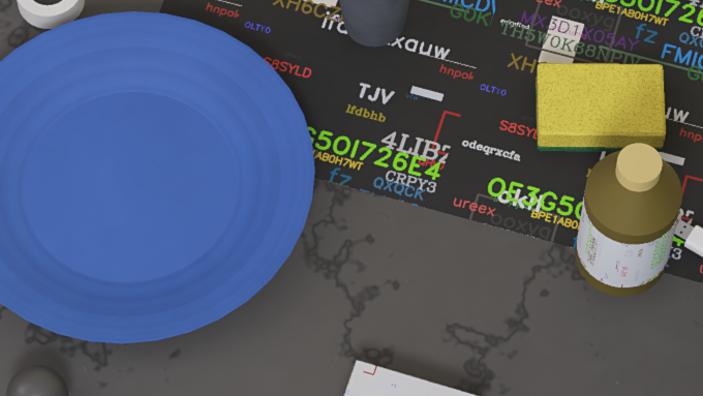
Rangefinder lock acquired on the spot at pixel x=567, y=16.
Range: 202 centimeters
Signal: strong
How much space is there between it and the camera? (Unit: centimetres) 202 centimetres.
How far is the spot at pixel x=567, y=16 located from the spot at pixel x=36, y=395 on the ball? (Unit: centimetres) Approx. 50 centimetres.
